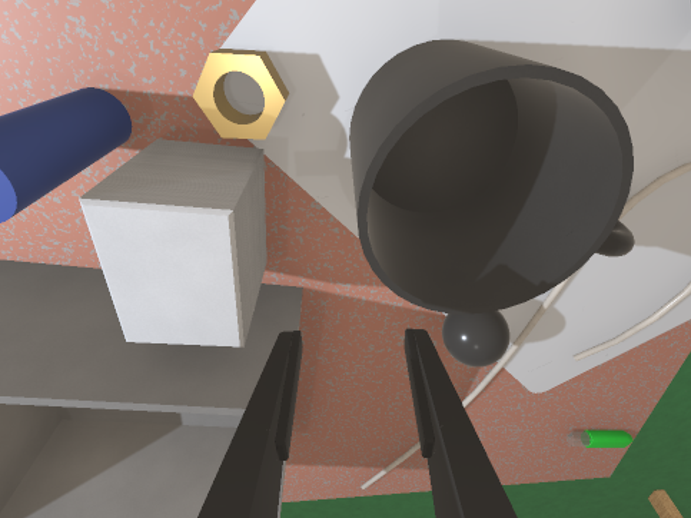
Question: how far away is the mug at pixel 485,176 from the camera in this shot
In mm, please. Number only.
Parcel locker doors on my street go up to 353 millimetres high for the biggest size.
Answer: 187

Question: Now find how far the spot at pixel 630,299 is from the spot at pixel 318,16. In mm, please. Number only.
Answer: 252

